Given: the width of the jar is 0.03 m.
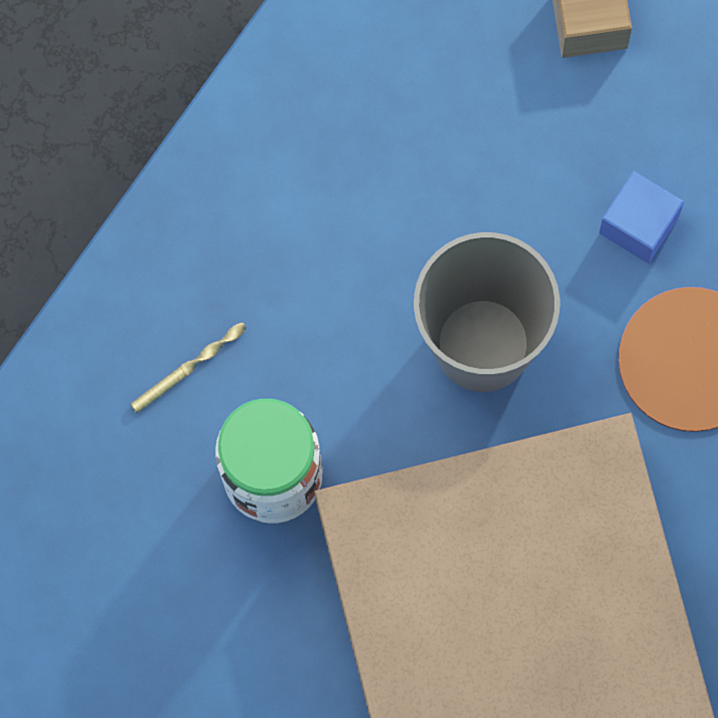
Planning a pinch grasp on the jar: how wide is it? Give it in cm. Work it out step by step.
Real size = 3.0 cm, as given
Answer: 3.0 cm
